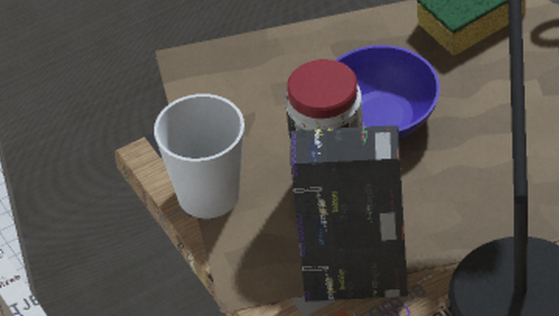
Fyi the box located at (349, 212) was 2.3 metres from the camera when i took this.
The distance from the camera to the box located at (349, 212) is 2.3 metres.
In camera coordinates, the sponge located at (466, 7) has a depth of 2.6 metres.
